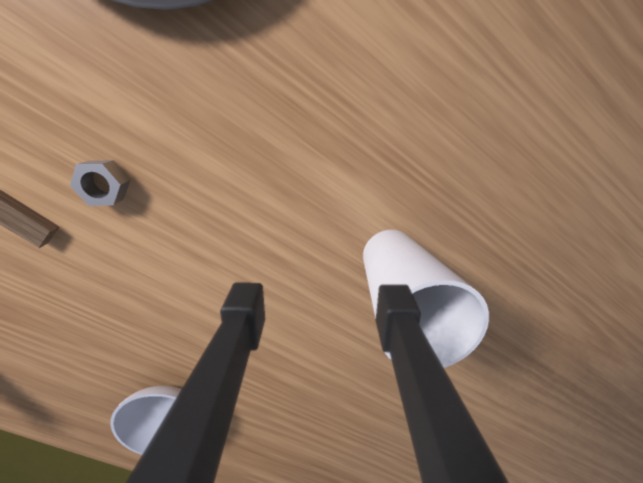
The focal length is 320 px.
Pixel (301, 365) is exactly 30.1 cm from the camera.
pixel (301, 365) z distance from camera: 30.1 cm
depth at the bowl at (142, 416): 30.4 cm
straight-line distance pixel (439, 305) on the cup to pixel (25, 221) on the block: 28.7 cm
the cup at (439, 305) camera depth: 21.6 cm
